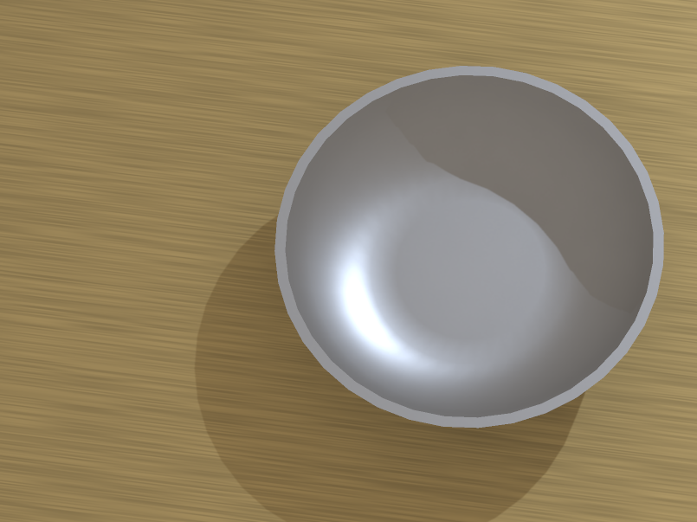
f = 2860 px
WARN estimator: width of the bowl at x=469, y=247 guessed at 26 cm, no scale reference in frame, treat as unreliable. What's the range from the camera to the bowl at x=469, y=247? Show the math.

True span ≈ 10.9 cm
Edge pixels: (276, 238), (662, 254)
Span in the image = √((662 − 276)² + (254 − 238)²) = 386 px
Depth = focal length × true span / span in the image = 2860 × 10.9 / 386 = 80.8 cm
